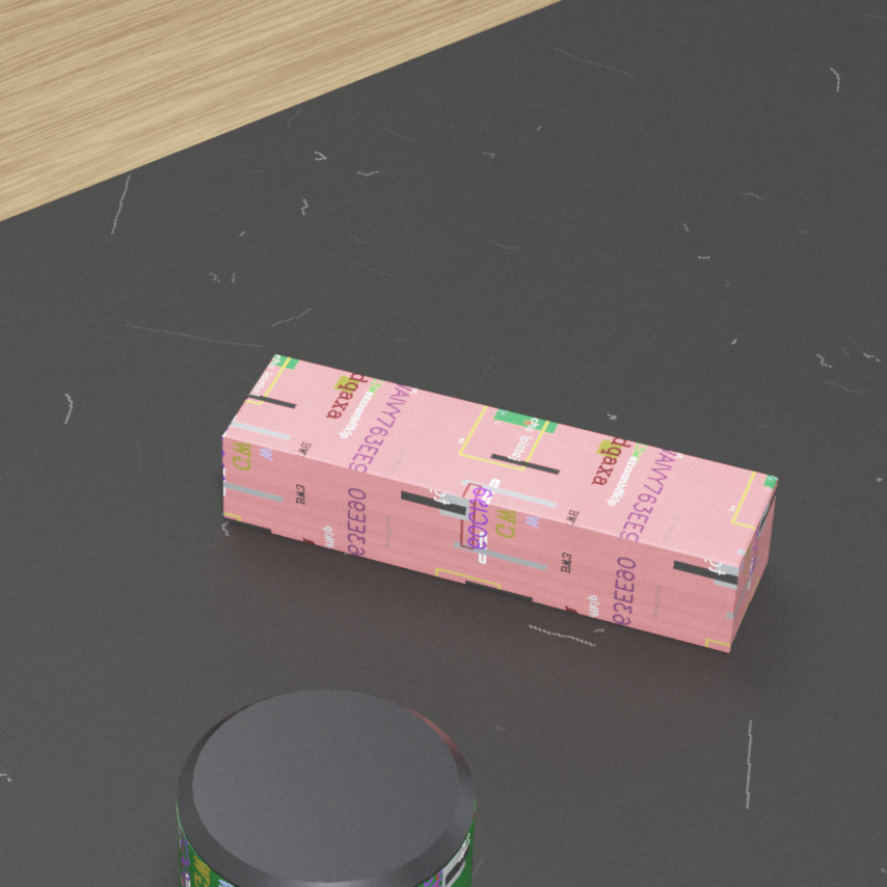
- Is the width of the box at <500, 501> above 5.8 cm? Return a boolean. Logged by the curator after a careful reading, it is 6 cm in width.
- True
